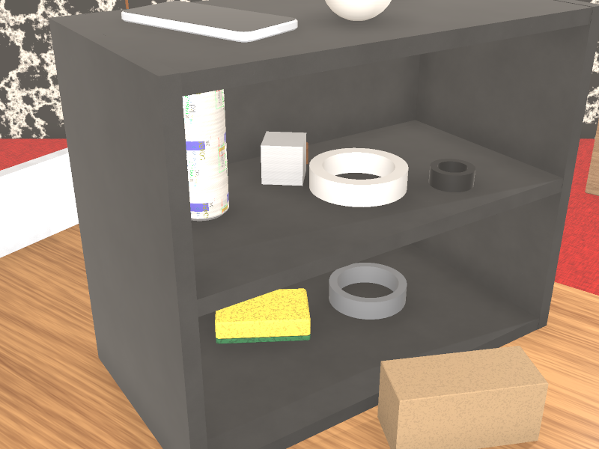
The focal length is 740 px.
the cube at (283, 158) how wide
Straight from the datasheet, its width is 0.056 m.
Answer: 0.056 m
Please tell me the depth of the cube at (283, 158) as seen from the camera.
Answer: 0.936 m
